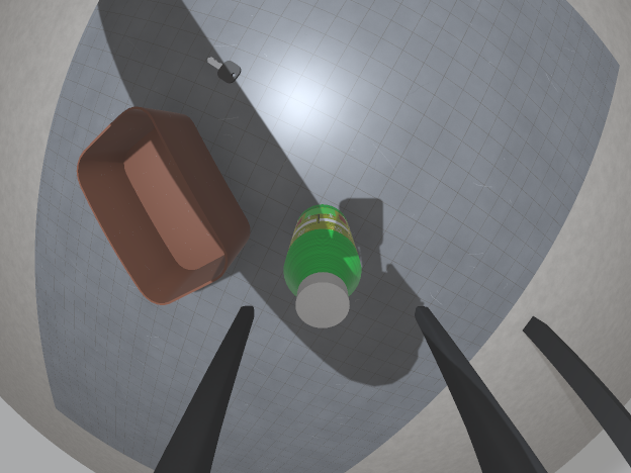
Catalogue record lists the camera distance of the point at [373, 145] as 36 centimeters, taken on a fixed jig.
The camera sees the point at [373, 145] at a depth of 36 centimeters.
